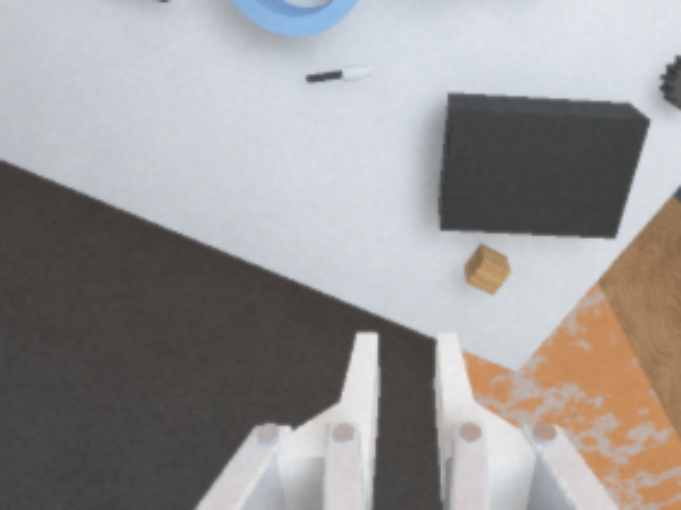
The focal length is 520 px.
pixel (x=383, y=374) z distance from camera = 0.7 meters.
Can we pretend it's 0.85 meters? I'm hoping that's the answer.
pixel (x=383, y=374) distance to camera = 0.7 meters.
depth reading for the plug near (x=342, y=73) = 0.4 meters.
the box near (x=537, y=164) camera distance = 0.38 meters.
